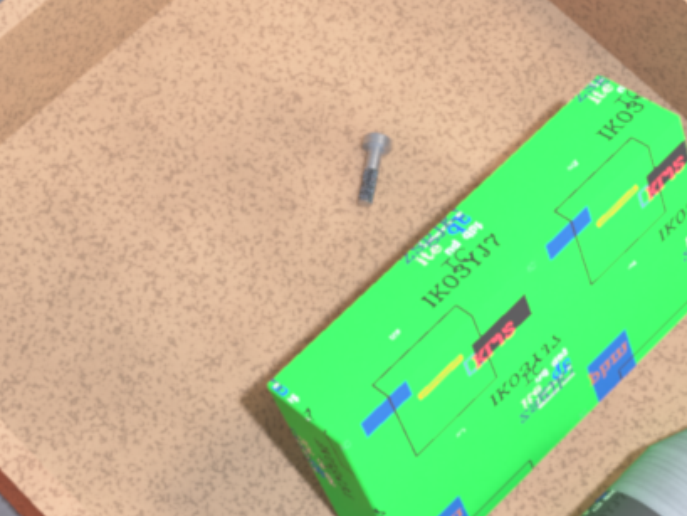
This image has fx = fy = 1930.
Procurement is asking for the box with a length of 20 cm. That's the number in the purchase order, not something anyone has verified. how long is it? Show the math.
Distance from the camera ≈ 66.0 cm
Opposite edges: (330, 497), (684, 143)
Apparent size = √((684 − 330)² + (497 − 143)²) = 501 px
Physical size = distance from the camera × apparent size / focal length = 66.0 × 501 / 1930 = 17.1 cm
